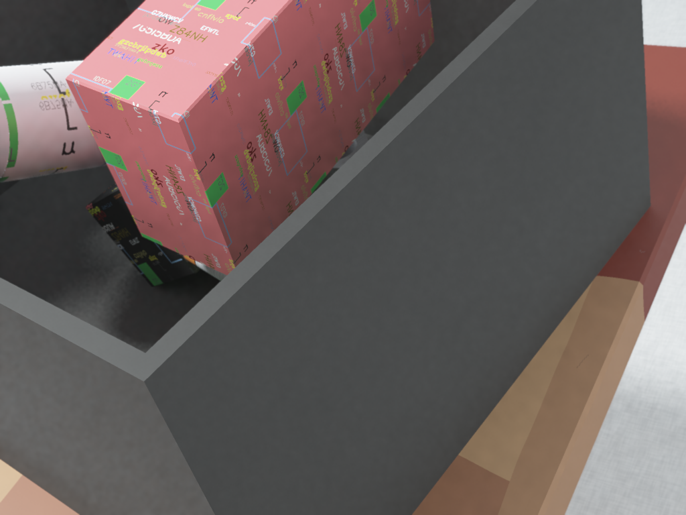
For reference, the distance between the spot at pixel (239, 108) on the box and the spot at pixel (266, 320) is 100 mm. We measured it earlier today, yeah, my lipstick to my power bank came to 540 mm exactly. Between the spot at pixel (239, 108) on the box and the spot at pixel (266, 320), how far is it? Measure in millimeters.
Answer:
100 mm
